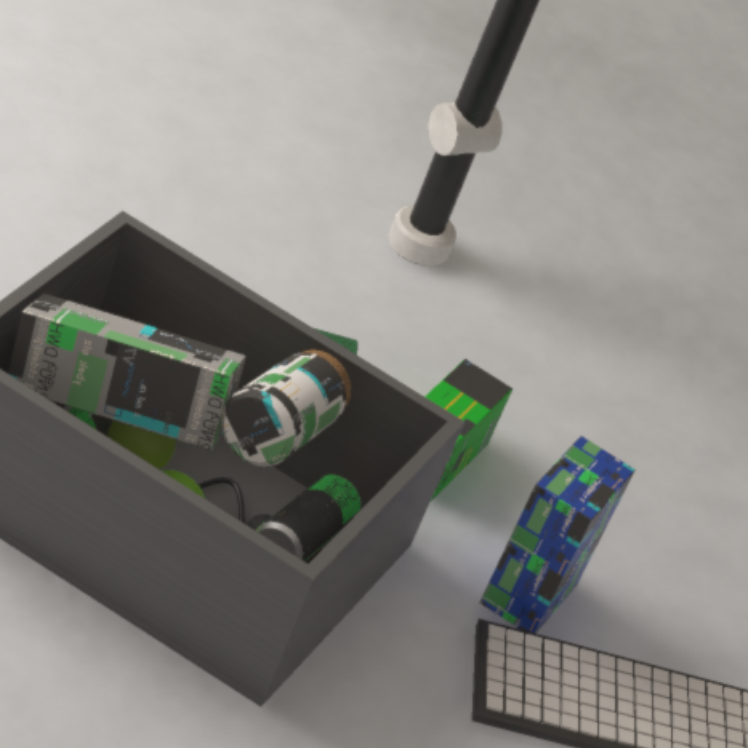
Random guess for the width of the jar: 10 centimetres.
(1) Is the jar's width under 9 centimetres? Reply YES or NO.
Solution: YES
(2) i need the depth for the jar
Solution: ~233 centimetres
